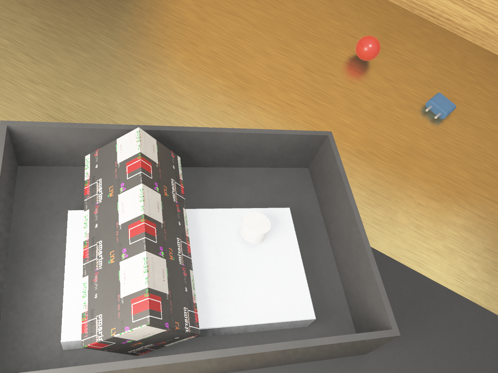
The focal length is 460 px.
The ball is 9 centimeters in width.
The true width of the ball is 9 centimeters.
